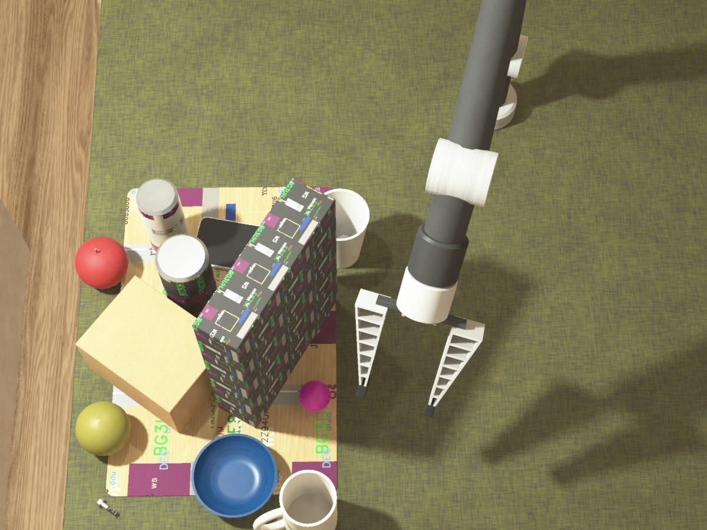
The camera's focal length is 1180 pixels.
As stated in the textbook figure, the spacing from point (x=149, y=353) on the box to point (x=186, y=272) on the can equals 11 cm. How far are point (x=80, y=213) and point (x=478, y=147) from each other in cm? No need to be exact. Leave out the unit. 169
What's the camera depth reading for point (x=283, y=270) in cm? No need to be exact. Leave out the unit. 129
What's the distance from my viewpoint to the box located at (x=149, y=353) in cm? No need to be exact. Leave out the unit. 146
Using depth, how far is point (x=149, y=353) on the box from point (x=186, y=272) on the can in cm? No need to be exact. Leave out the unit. 11
